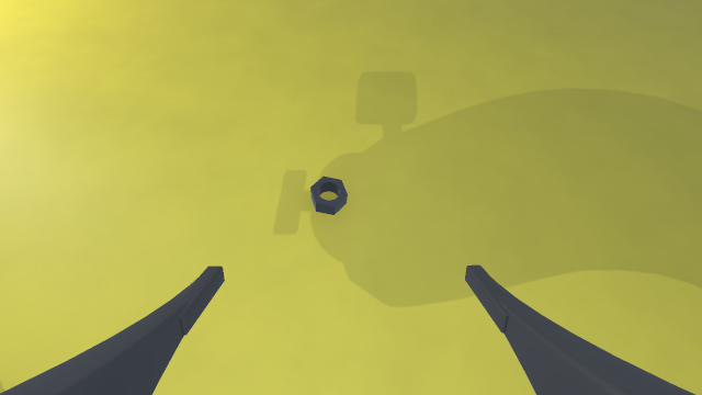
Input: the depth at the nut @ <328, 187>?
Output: Approximately 0.235 m.
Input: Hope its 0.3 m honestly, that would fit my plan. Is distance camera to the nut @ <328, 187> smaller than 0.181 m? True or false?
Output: False.
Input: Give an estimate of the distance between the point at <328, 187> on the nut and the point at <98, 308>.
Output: Approximately 0.168 m.
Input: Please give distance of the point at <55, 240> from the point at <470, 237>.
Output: Approximately 0.299 m.
